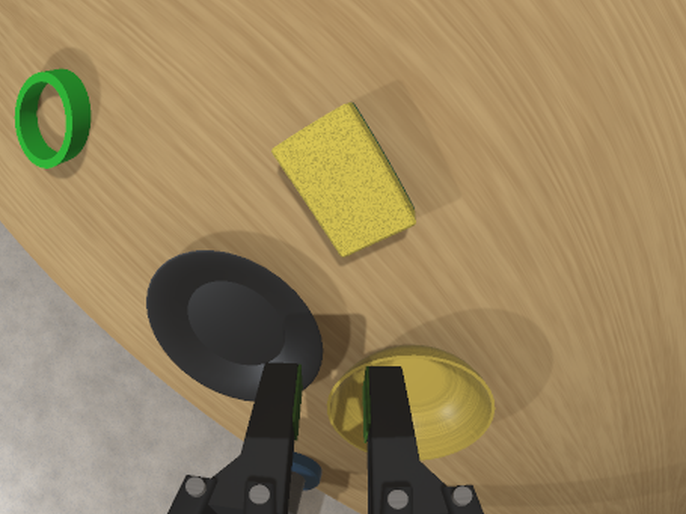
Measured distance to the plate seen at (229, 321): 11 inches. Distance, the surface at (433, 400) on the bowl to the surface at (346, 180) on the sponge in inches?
Approximately 8 inches
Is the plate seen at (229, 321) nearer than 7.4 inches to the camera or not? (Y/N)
N
